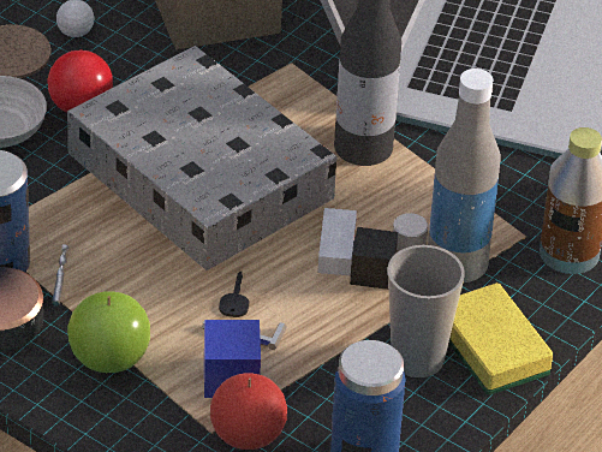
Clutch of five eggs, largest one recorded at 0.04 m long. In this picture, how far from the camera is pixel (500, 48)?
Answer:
2.97 m
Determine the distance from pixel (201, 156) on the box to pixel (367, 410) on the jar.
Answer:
0.4 m
